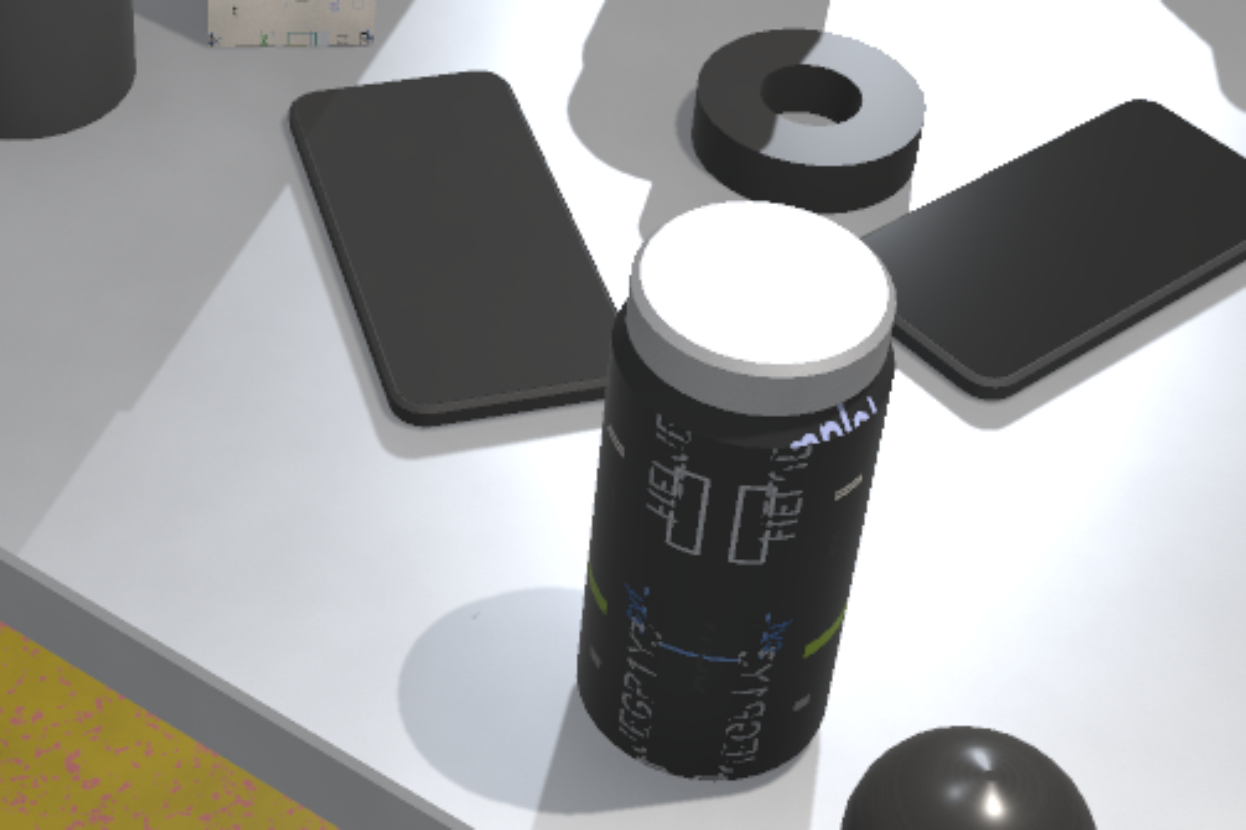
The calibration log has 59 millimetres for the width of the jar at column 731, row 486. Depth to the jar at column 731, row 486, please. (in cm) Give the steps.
Physical size = 5.9 cm (given)
Endpoints: (597, 474), (865, 507)
Size in the image = √((865 − 597)² + (507 − 474)²) = 270 px
Focal length ≈ 2520 px
Distance = focal length × physical size ÷ size in the image = 2520 × 5.9 ÷ 270 = 55.1 cm
